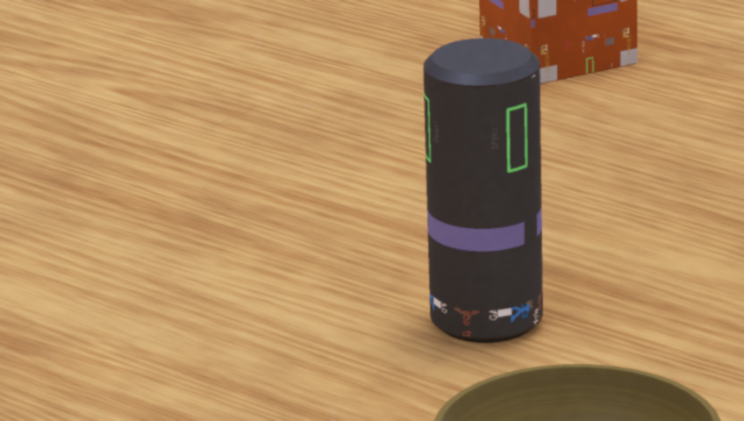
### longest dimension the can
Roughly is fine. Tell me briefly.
14 cm, roughly.

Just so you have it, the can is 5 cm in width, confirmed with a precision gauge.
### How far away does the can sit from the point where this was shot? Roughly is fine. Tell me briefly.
Depth: 139 cm.

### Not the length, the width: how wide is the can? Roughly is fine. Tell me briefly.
5 cm, going by the figure you gave.

